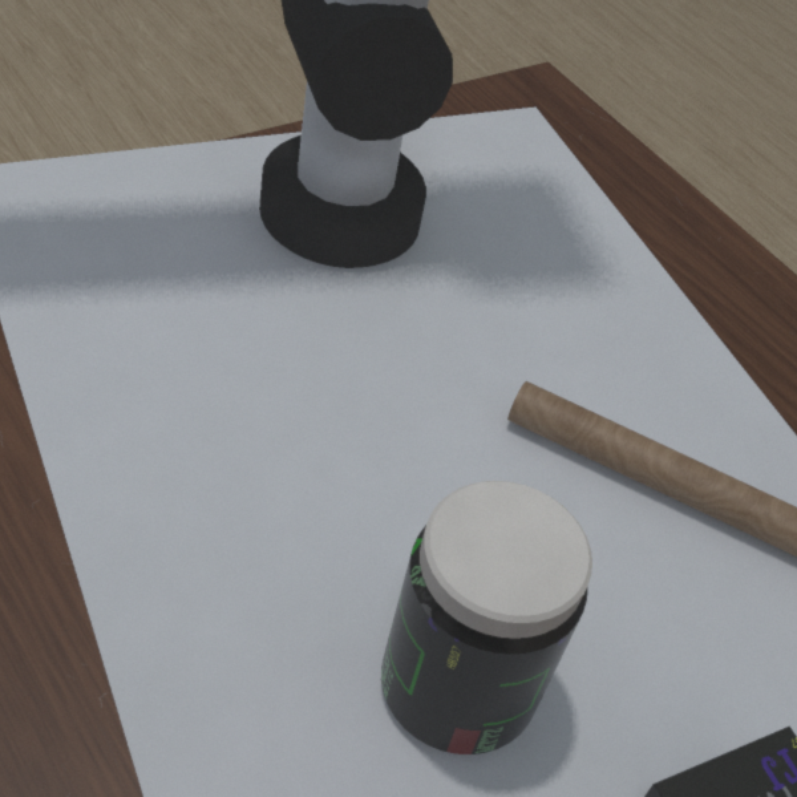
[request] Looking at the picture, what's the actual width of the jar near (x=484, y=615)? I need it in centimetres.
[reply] I'd say 7.1 cm.
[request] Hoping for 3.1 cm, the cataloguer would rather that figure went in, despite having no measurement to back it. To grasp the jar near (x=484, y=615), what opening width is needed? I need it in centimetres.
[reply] 7.1 cm or so.
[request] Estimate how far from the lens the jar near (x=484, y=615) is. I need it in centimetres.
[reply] I'd estimate 44.2 cm.
